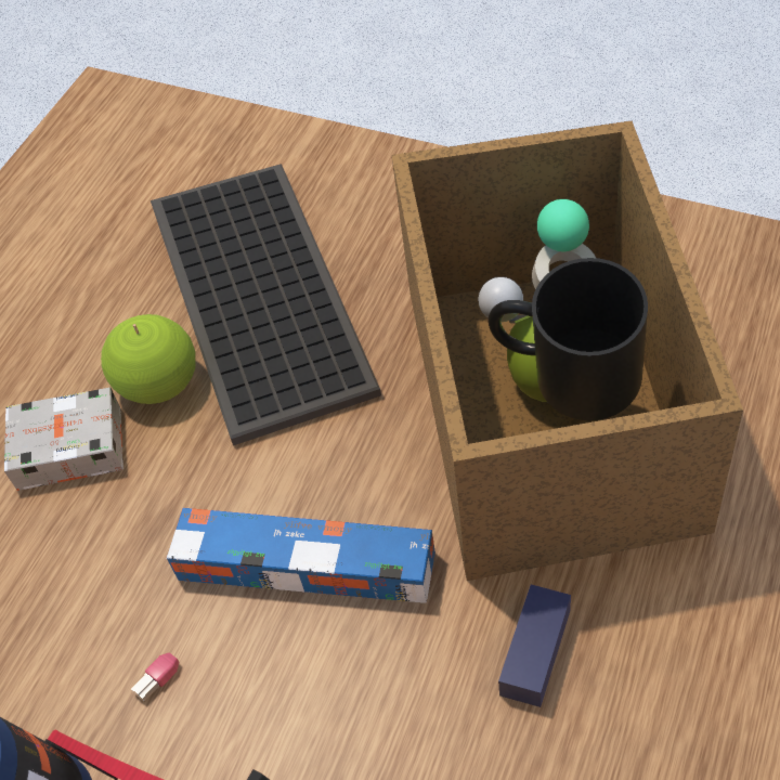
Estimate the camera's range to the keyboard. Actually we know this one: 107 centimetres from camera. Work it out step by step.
Depth ≈ 107.0 cm, as given
Answer: 107.0 cm
